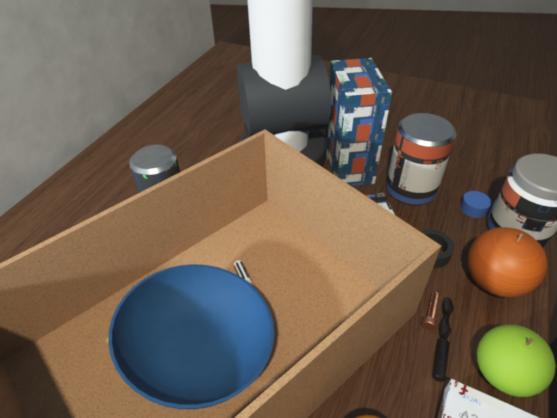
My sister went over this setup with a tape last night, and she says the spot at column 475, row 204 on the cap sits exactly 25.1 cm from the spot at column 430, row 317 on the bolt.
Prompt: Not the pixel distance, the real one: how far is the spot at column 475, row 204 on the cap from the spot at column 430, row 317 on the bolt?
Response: 25.1 cm

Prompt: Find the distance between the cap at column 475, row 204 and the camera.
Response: 73 cm

